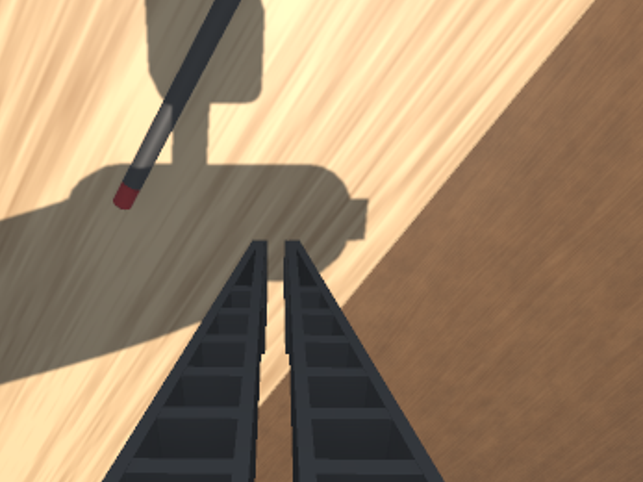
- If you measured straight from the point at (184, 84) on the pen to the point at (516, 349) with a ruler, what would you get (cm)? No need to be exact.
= 109
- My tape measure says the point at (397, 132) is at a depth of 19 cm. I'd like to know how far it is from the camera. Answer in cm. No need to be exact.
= 19
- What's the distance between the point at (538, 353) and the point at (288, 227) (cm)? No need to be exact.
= 97
